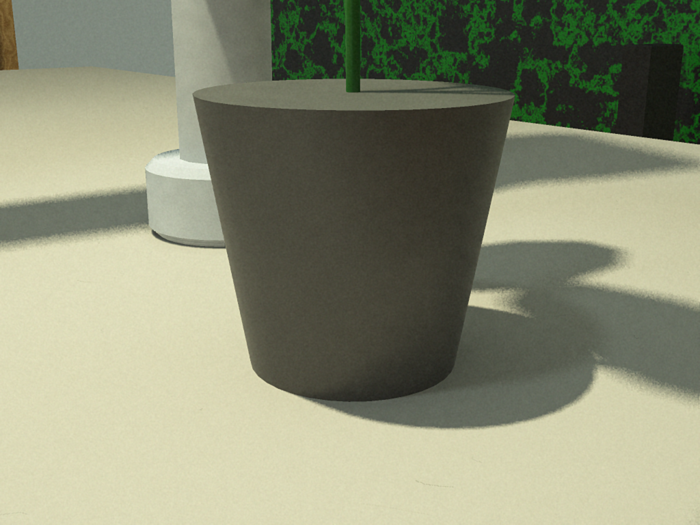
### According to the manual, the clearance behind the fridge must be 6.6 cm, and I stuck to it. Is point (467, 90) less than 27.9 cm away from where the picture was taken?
Yes.

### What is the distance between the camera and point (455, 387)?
Measured from the camera, point (455, 387) is 24 cm away.

